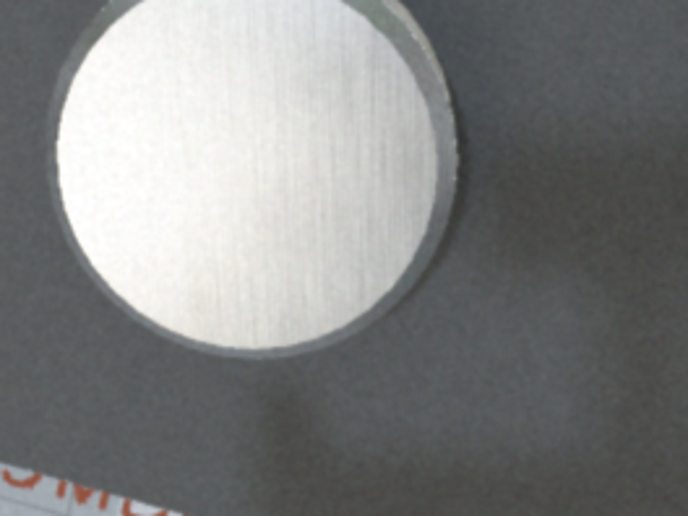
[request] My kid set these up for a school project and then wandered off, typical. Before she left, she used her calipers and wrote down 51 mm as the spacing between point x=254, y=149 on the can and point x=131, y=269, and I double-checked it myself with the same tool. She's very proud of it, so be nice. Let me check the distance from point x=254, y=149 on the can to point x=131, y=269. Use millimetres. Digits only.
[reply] 51
